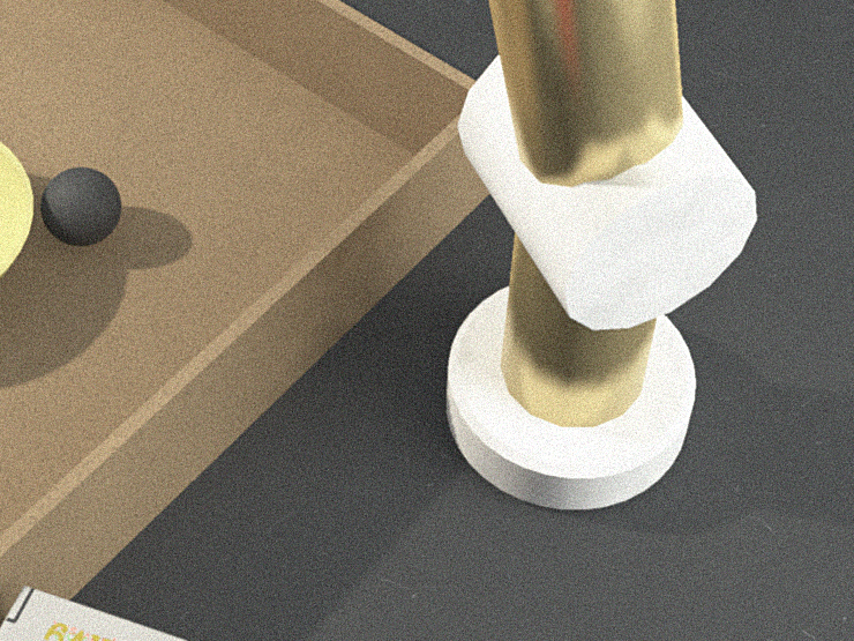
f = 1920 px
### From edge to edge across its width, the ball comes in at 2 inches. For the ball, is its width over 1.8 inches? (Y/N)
Y

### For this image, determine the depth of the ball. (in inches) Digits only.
48.9

